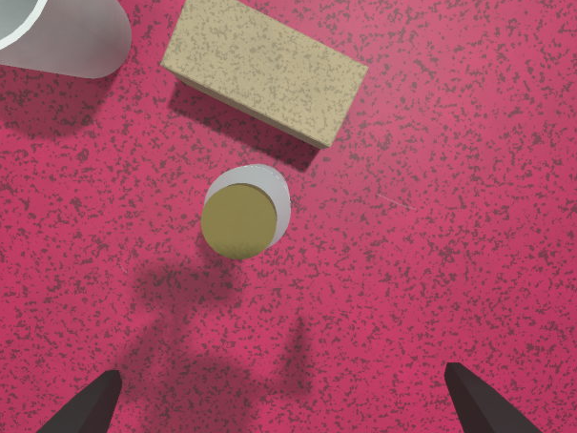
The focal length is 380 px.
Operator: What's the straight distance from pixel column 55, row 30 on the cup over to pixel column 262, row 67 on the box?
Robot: 9.3 centimetres
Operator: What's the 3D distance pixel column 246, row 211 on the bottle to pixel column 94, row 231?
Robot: 16.9 centimetres
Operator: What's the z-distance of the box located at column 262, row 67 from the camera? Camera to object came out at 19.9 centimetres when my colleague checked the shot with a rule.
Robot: 19.9 centimetres
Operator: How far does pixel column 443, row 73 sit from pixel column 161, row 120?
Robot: 19.1 centimetres
